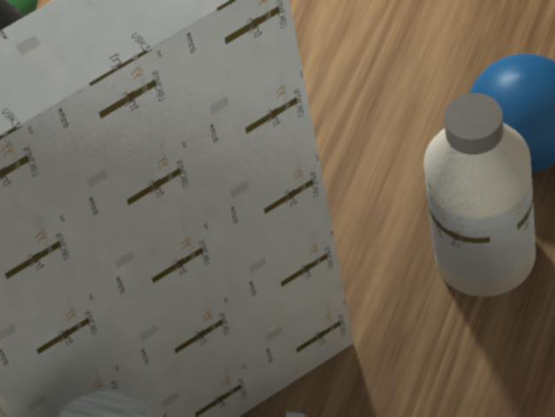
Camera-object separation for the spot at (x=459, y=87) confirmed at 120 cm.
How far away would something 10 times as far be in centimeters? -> That would be 1200 cm.
